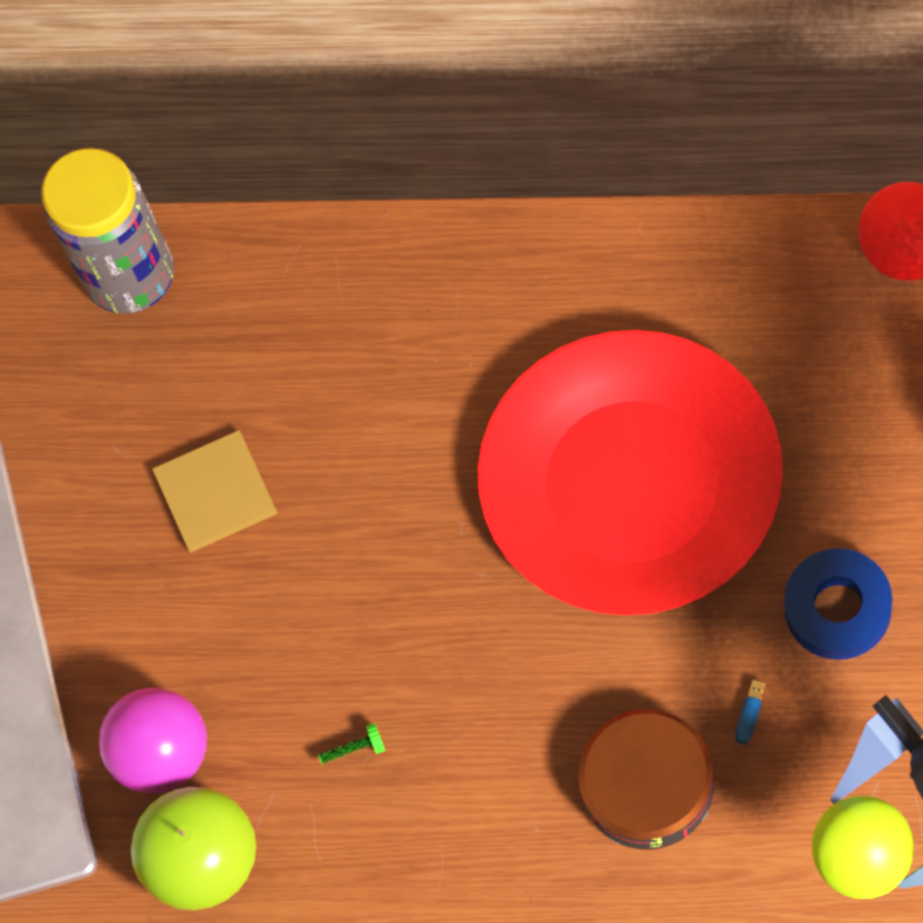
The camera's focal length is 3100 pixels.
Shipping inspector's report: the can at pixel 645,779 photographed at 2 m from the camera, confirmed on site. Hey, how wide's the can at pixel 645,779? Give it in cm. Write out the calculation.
Distance from the camera = 200.0 cm, as given
Edges: (579, 779), (712, 779)
Size in pixels = 712 − 579 = 133 px
Actual size = distance from the camera × size in pixels / focal length = 200.0 × 133 / 3100 = 8.6 cm
